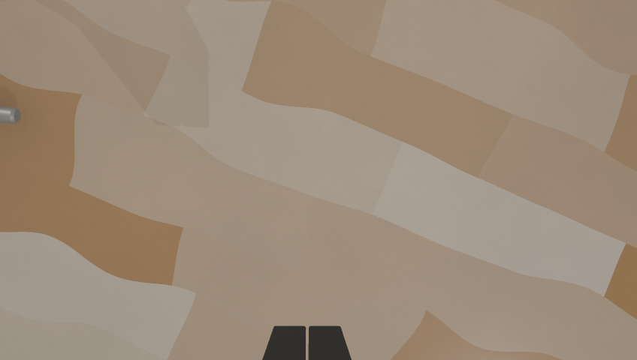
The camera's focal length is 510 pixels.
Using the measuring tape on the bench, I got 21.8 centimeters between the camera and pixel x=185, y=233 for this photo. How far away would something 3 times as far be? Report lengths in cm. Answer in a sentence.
That comes to 65.4 centimeters.

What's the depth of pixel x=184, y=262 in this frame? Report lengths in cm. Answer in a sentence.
That's 22 centimeters.

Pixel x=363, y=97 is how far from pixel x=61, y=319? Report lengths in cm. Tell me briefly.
16.3 centimeters

